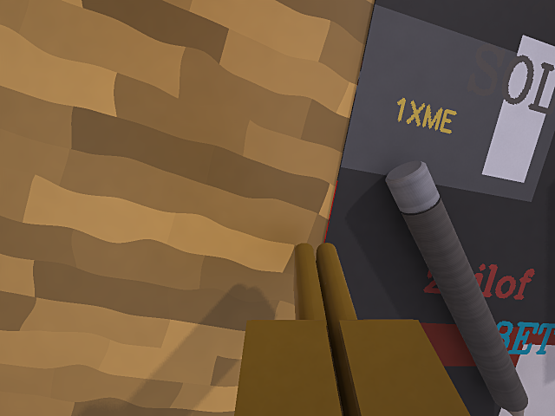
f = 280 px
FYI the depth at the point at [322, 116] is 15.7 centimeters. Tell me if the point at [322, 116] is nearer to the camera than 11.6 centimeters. no
